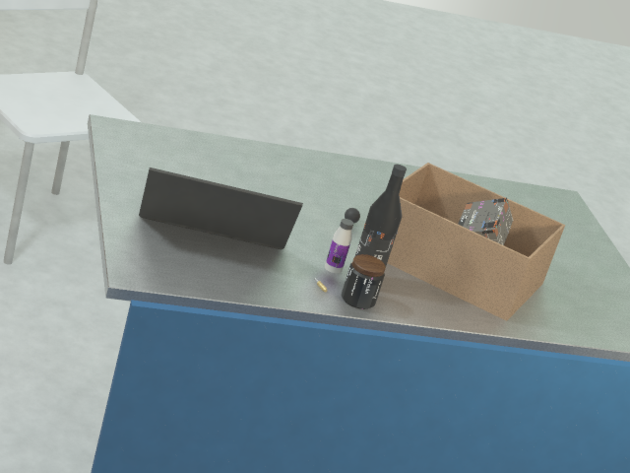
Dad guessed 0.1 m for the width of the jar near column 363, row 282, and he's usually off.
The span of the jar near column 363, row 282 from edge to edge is 0.08 m.
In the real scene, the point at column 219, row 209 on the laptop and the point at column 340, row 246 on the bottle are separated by 0.29 m, point to point.
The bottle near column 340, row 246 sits 3.41 m from the camera.
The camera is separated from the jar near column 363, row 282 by 3.29 m.
